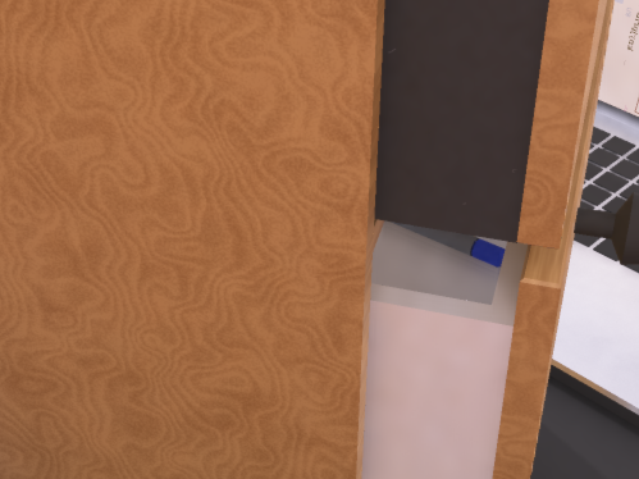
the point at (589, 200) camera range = 790mm
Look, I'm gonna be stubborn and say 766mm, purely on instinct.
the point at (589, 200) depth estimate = 790mm
